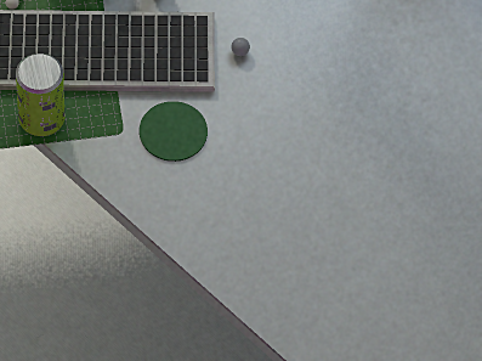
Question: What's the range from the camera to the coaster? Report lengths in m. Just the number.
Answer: 3.59

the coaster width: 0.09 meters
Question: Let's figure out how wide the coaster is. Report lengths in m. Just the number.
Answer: 0.09

